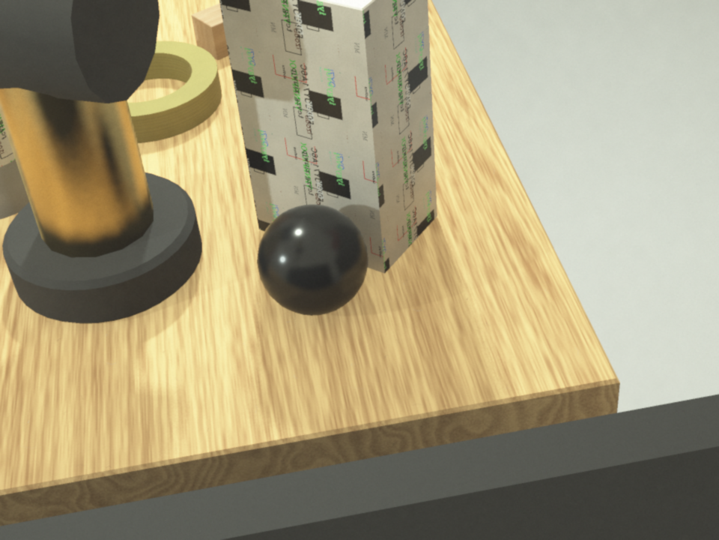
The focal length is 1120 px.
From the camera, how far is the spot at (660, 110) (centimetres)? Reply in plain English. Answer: Estimated at 228 centimetres.
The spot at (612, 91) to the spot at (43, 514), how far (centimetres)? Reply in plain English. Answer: I'd say 194.3 centimetres.
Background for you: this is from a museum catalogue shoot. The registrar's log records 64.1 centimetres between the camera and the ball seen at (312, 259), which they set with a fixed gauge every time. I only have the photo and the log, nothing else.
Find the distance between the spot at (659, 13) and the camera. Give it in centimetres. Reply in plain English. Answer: Depth: 259.2 centimetres.
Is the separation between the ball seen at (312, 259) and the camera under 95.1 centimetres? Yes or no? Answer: yes
